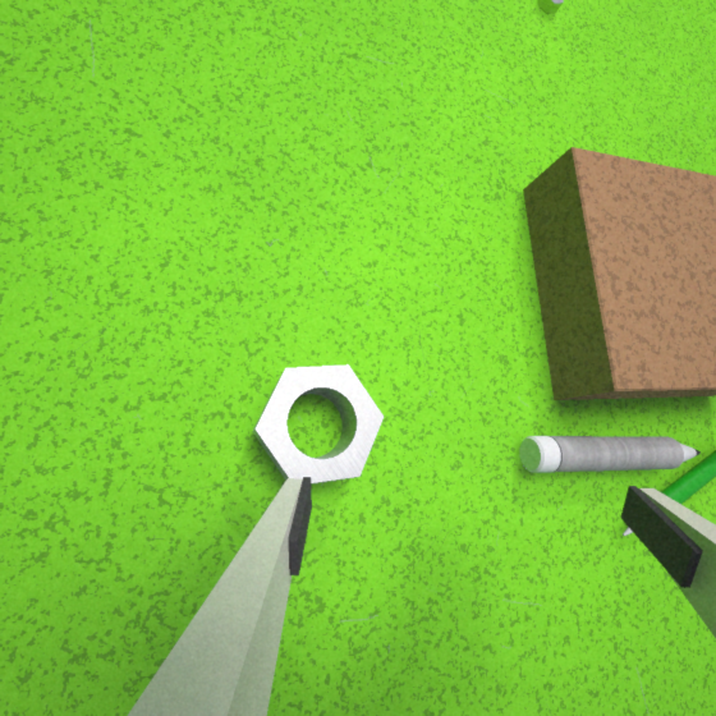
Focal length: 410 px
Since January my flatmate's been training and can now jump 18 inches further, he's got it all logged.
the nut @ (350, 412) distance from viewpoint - 6 inches.
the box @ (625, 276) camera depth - 7 inches.
